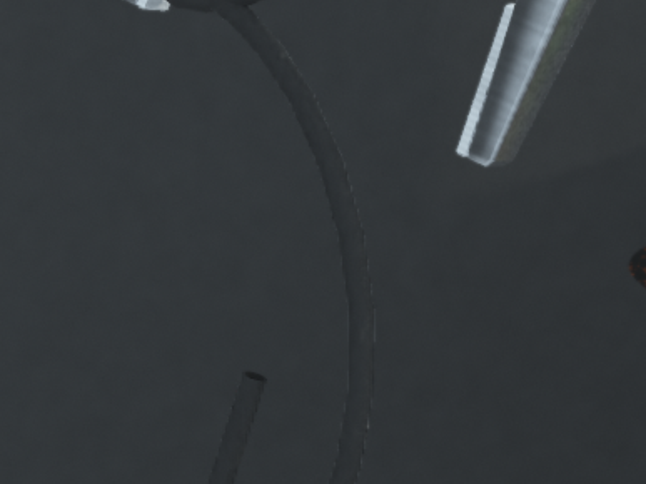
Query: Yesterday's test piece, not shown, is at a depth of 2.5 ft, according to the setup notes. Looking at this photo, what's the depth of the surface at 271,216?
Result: 4 ft
